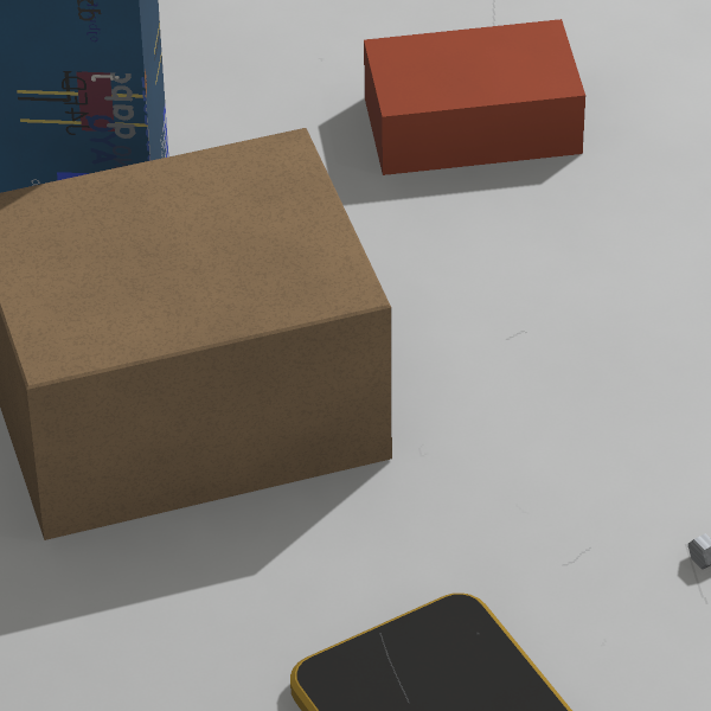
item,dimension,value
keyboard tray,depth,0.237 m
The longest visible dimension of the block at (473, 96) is 0.077 m.
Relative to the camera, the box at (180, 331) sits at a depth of 0.98 m.
